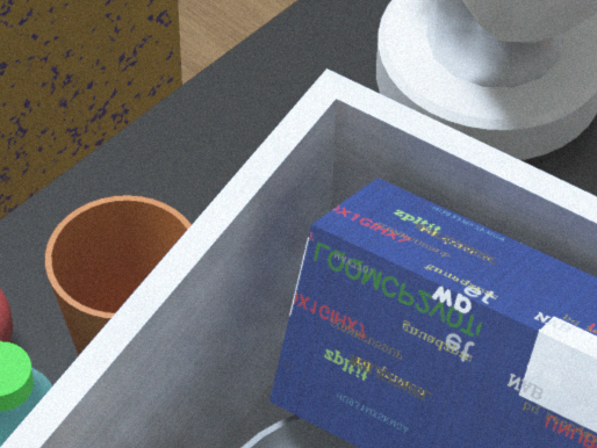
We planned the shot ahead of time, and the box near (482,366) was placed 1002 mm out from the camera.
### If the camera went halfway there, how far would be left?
501 mm

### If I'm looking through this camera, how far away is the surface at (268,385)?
~1202 mm

